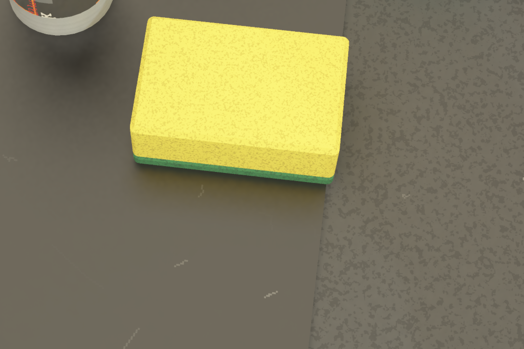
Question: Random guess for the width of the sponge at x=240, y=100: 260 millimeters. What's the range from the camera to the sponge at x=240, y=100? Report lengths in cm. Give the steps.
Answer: Actual size ≈ 8.6 cm
Opposite edges: (136, 88), (342, 111)
Size in pixels = √((342 − 136)² + (111 − 88)²) = 207 px
Focal length ≈ 1280 px
Distance from the camera = focal length × actual size / size in pixels = 1280 × 8.6 / 207 = 53.2 cm
